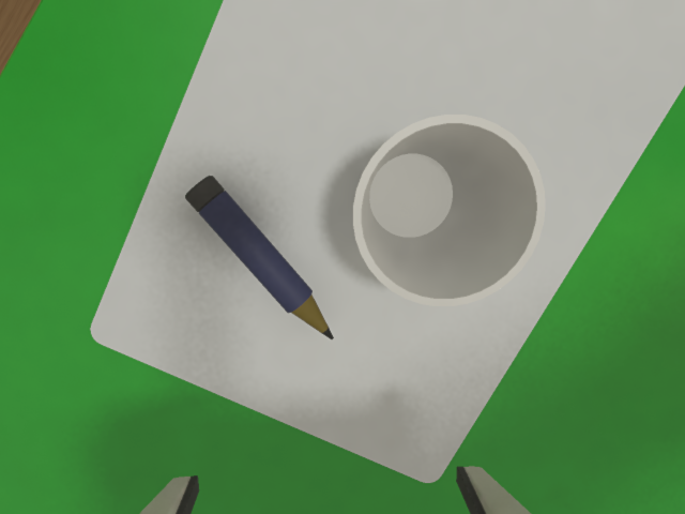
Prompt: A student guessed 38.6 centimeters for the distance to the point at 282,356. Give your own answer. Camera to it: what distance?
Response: 26.1 centimeters

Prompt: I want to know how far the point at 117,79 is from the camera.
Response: 22.6 centimeters

